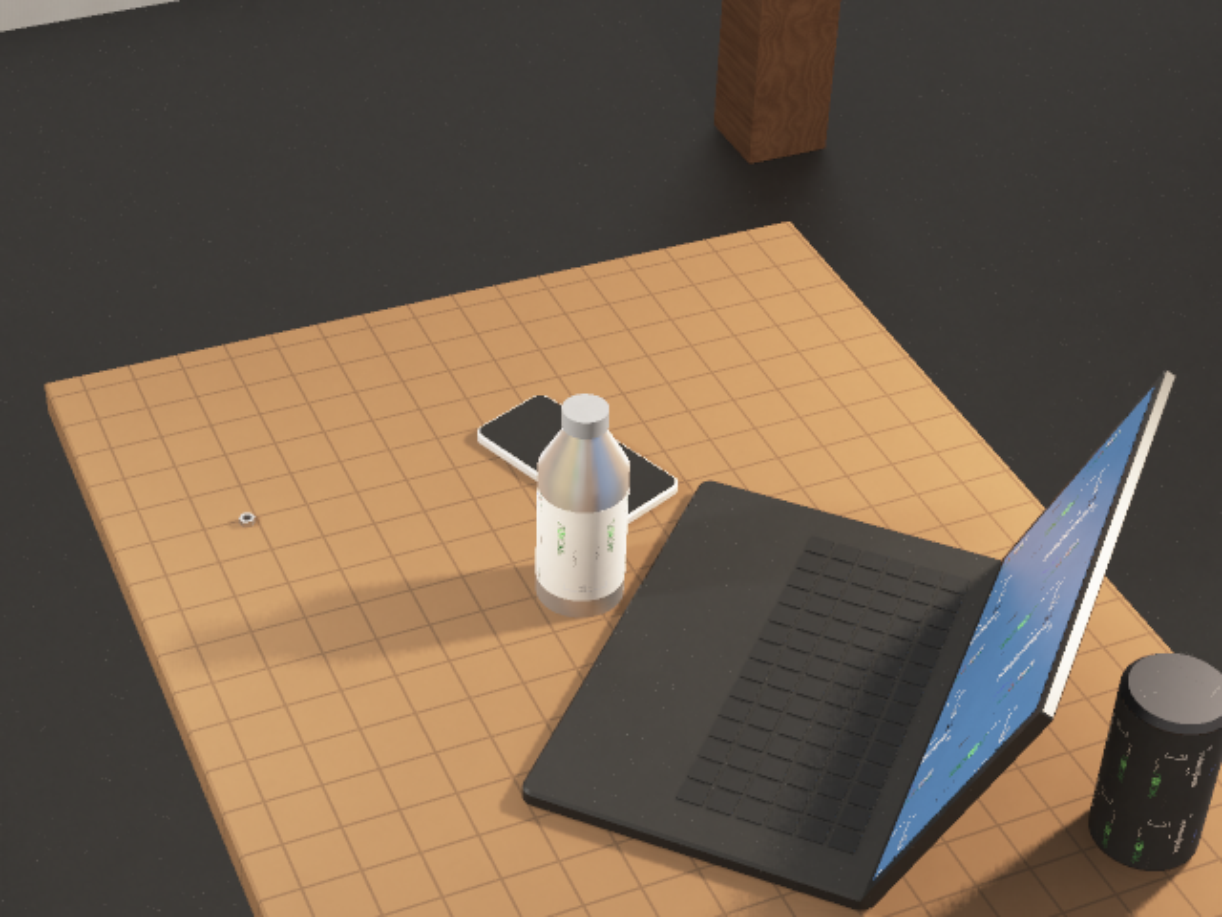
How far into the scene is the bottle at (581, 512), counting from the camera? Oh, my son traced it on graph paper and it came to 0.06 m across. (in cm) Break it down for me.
True size = 6.0 cm (your figure)
Edge pixels: (536, 504), (626, 506)
Size in pixels = sqrt((626 - 536)**2 + (506 - 504)**2) = 90 px
Focal length ~ 2350 px
Distance = focal length * true size / size in pixels = 2350 * 6.0 / 90 = 156.7 cm
